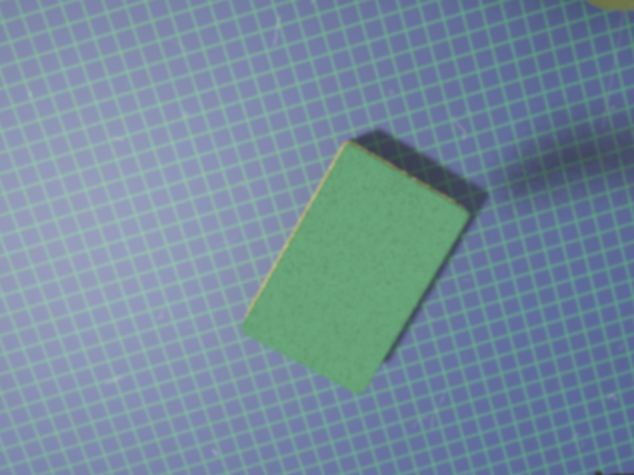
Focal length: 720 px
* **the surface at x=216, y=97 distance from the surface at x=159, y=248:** 0.085 m.
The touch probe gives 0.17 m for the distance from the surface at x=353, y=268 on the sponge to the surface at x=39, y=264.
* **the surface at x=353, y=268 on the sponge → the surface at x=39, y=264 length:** 0.17 m.
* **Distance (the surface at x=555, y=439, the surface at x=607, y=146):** 0.168 m.
